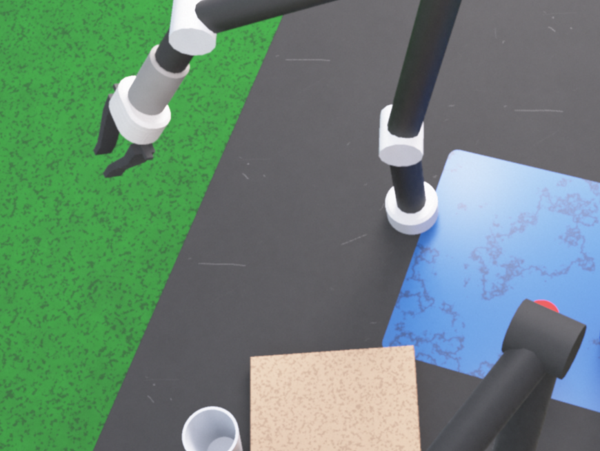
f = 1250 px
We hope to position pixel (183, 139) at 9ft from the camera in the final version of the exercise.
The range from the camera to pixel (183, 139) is 9.2ft.
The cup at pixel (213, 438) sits 5.1ft from the camera.
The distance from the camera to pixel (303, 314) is 5.3ft.
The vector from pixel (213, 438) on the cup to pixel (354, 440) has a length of 0.6ft.
